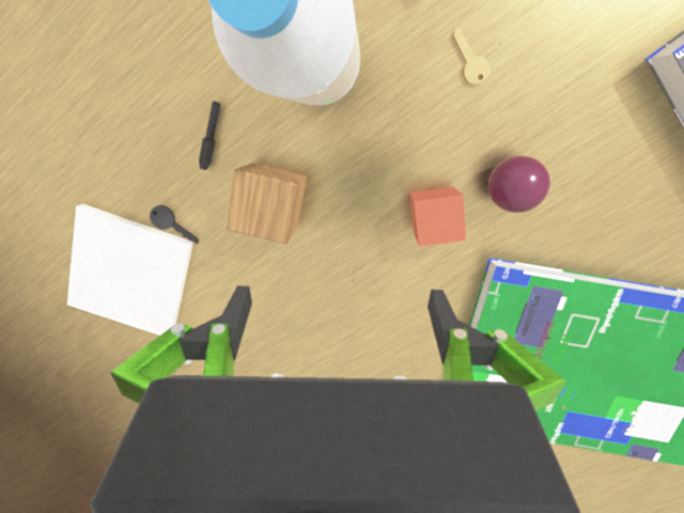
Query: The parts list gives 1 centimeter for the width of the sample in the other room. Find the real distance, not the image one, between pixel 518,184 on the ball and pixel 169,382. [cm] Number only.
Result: 25.5
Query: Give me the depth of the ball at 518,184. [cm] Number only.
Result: 26.9
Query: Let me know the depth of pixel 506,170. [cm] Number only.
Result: 27.5
